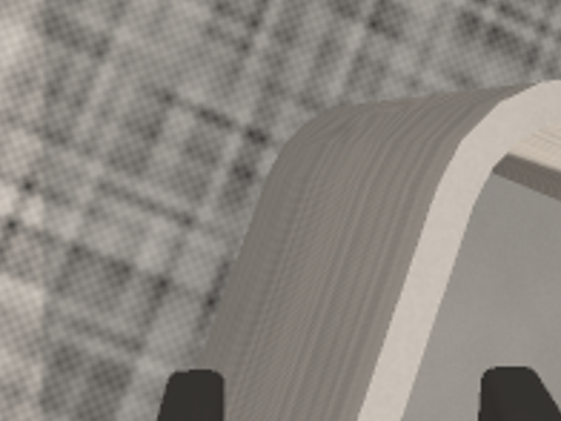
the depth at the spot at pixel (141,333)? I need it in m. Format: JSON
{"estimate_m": 0.183}
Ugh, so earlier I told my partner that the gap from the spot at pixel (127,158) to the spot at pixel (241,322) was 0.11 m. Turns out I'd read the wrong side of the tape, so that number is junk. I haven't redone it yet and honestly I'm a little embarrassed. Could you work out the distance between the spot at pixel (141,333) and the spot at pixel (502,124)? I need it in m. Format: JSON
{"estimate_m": 0.084}
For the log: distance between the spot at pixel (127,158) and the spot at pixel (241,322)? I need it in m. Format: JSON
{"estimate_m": 0.035}
